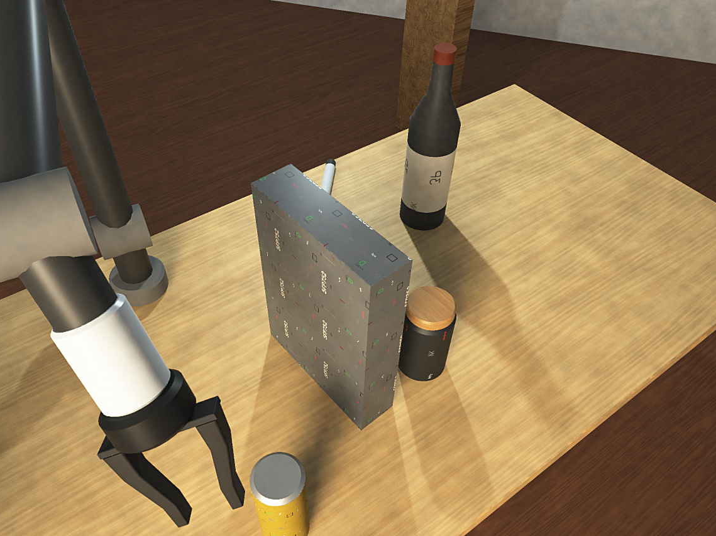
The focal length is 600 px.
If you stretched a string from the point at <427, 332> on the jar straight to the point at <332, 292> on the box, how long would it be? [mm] 158
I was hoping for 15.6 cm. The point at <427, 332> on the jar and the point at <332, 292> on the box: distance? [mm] 158
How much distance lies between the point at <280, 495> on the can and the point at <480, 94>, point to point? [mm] 2205
